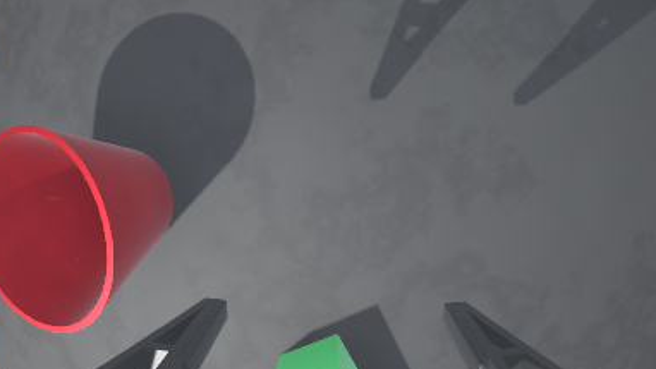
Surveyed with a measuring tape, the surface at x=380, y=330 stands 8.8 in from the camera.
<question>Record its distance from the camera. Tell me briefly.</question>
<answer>According to the information above, 8.8 in.</answer>
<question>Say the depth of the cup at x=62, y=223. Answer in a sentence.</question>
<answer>The depth is 7.3 in.</answer>
